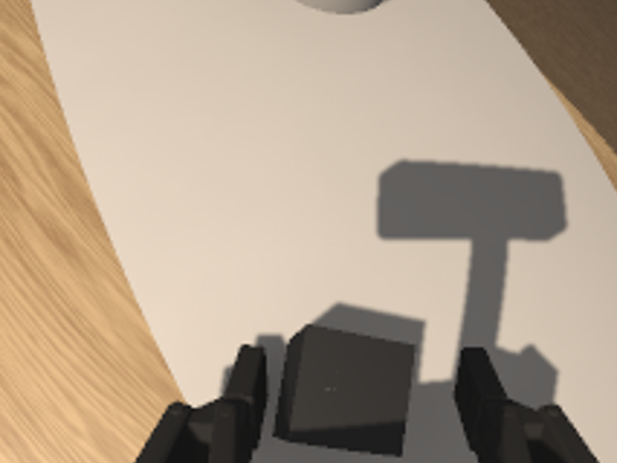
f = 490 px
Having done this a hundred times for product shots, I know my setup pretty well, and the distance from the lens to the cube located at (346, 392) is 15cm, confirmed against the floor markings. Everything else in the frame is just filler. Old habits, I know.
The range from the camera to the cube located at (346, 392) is 15cm.
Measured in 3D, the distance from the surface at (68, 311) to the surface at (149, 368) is 4.1cm.
